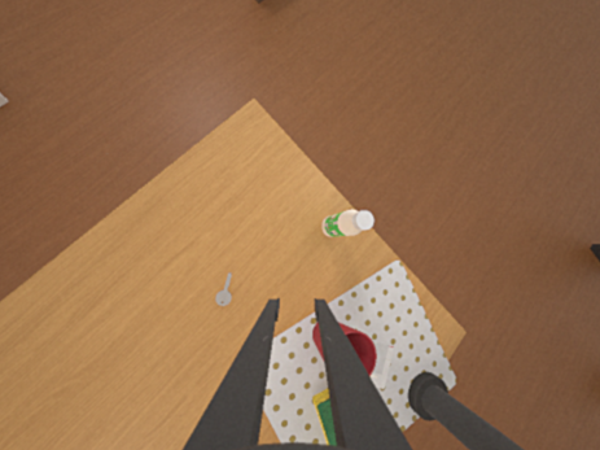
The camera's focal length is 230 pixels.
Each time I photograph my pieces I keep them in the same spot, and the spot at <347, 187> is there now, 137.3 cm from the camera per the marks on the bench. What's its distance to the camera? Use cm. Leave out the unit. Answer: 137.3
